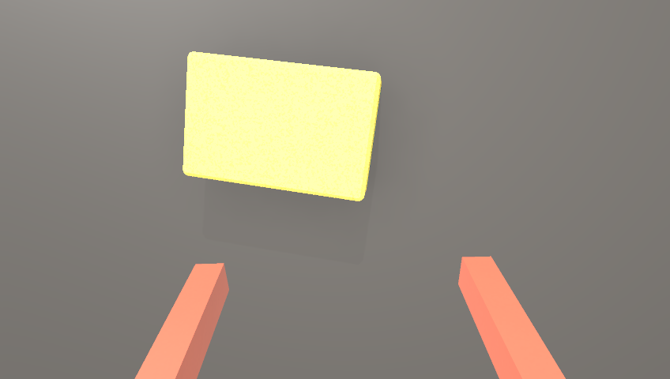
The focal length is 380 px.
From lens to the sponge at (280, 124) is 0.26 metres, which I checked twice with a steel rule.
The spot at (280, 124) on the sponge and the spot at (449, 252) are 0.164 metres apart.
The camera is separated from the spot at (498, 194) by 0.287 metres.
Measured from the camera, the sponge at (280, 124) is 0.26 metres away.
